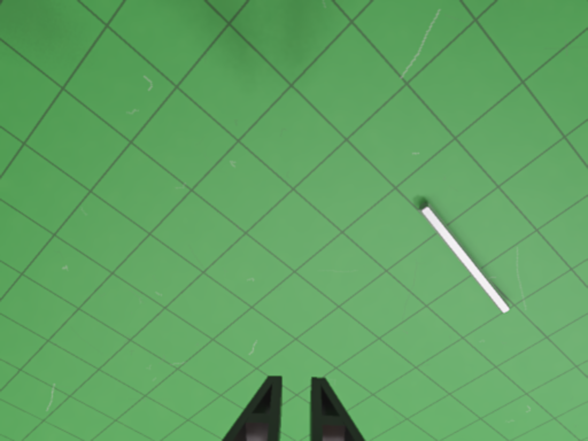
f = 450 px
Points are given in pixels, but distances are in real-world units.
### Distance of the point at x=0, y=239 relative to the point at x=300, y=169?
About 4.6 in apart.

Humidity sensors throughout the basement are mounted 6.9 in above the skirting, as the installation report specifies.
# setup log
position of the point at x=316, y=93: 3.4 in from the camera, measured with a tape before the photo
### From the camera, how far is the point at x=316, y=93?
Depth: 3.4 in.

